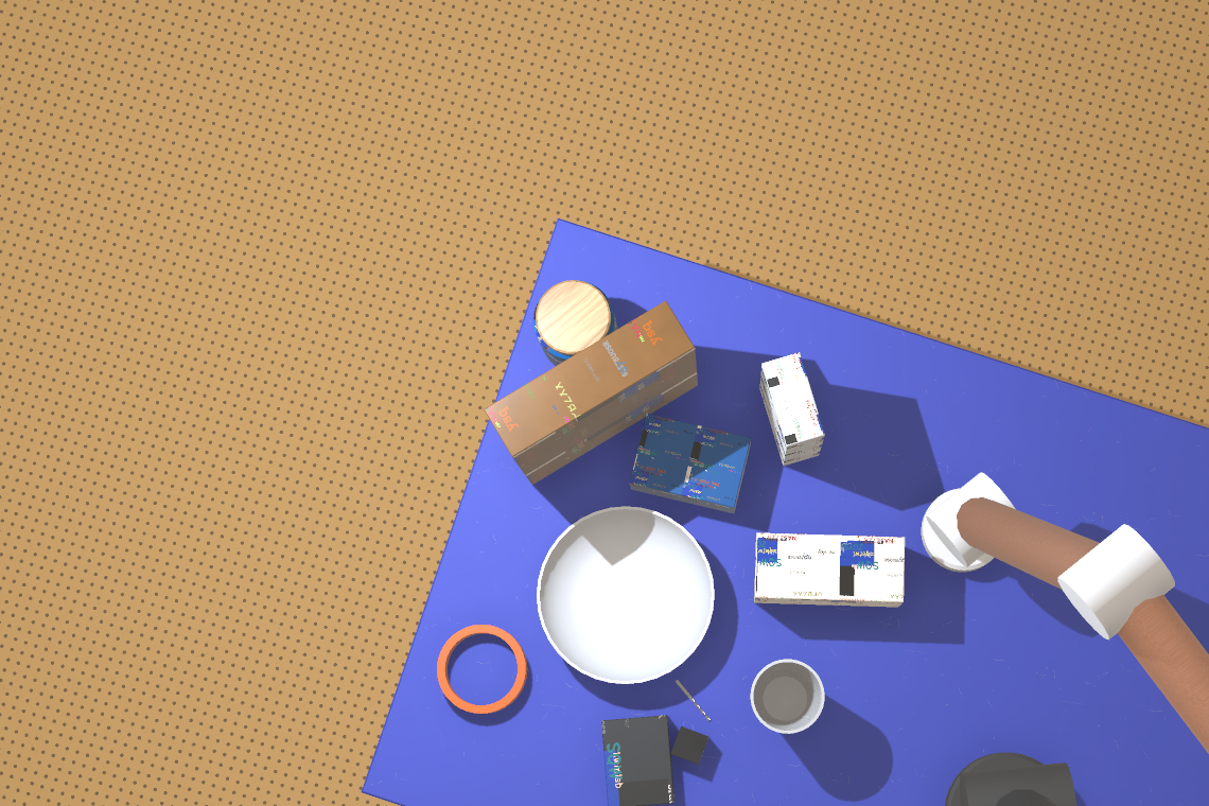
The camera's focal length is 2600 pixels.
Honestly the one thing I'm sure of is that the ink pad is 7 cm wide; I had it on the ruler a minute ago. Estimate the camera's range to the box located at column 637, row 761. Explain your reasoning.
Actual size ≈ 6.9 cm
Edge pixels: (604, 764), (671, 759)
Size in pixels = √((671 - 604)² + (764 - 759)²) = 67 px
Distance from the camera = focal length × actual size / size in pixels = 2600 × 6.9 / 67 = 267.8 cm
